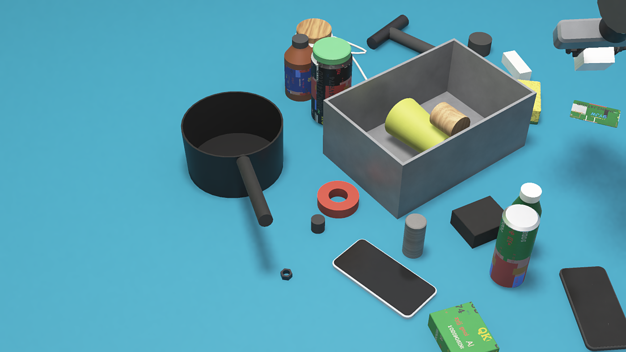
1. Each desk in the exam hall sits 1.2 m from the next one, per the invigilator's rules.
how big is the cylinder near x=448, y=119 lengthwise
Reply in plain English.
The span of the cylinder near x=448, y=119 along its longest direction is 0.06 m.
